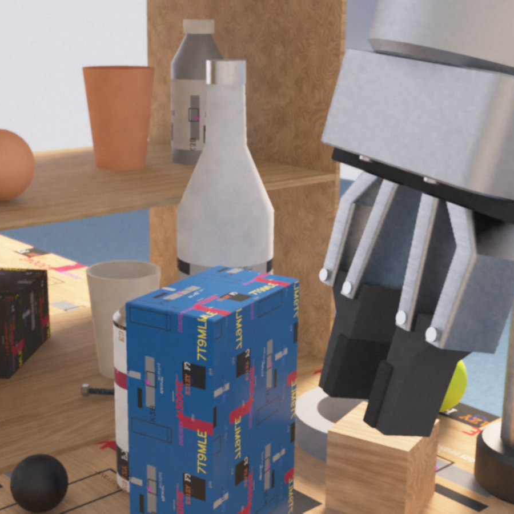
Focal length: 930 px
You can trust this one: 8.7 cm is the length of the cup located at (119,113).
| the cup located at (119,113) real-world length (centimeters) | 8.7 |
